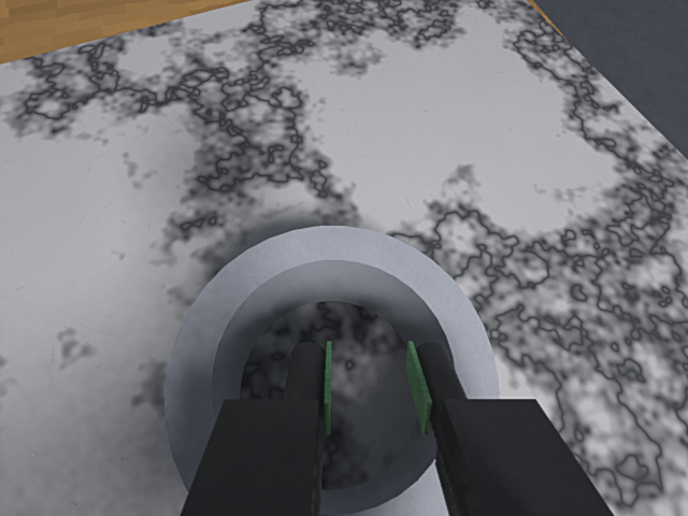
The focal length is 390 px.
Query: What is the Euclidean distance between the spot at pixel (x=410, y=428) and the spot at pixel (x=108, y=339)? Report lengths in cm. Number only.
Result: 13.4
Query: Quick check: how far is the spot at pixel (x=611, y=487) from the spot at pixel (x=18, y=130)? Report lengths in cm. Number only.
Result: 32.7
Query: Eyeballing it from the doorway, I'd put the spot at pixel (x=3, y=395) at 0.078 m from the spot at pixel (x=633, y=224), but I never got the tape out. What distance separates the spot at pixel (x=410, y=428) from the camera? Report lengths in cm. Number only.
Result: 16.1
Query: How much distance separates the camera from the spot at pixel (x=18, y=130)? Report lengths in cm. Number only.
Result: 20.8
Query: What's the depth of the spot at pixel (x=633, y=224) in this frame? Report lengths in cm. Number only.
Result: 20.9
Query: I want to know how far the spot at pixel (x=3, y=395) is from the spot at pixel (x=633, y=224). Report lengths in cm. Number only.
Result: 30.5
